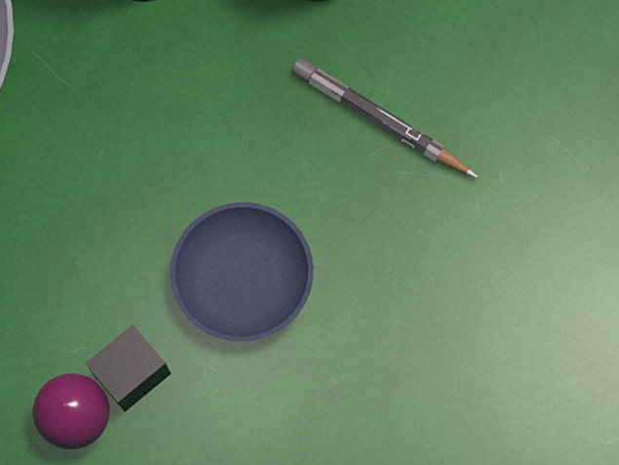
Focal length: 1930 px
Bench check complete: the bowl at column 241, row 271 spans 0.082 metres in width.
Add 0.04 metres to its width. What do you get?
That would be 0.122 metres.
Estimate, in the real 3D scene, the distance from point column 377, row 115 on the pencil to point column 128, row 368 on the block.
0.211 metres
